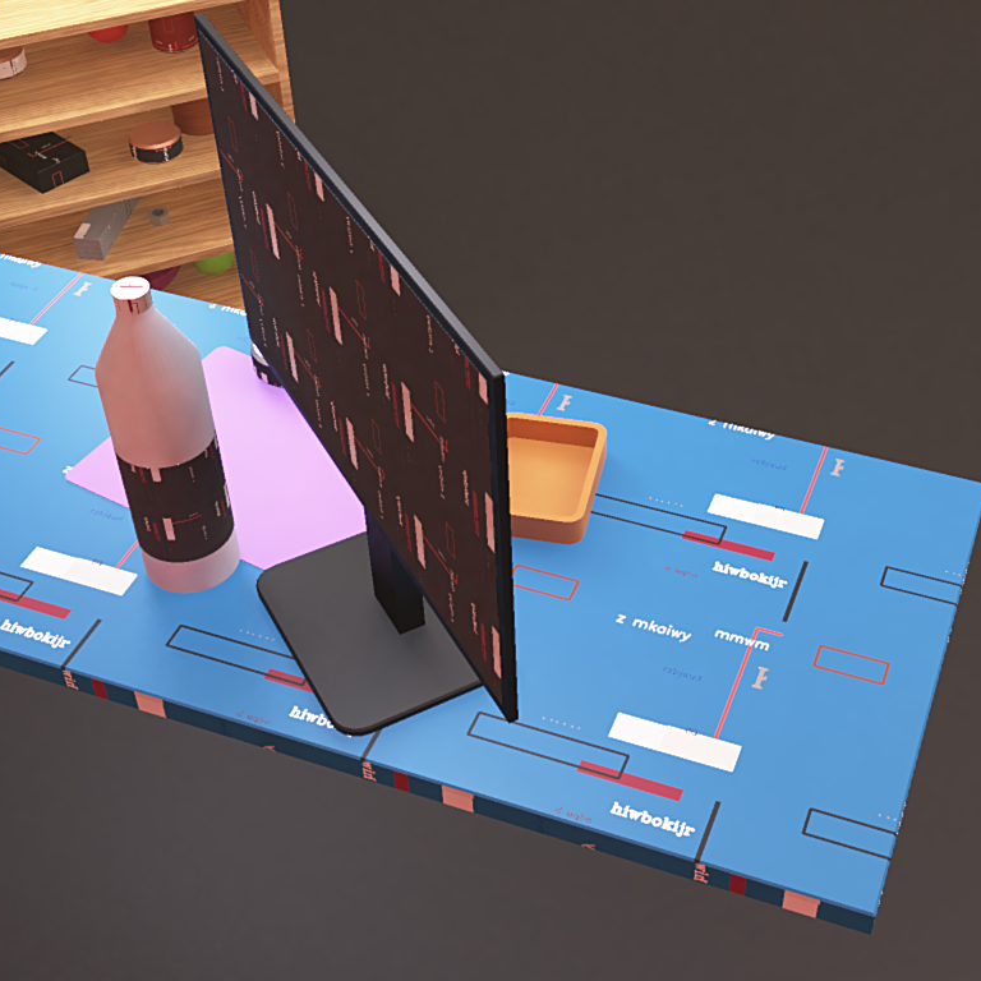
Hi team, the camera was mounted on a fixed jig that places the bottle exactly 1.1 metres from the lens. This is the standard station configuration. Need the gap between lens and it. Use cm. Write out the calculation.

Depth: about 110.0 cm, as given
There's nothing to calculate: the depth is 110.0 cm.
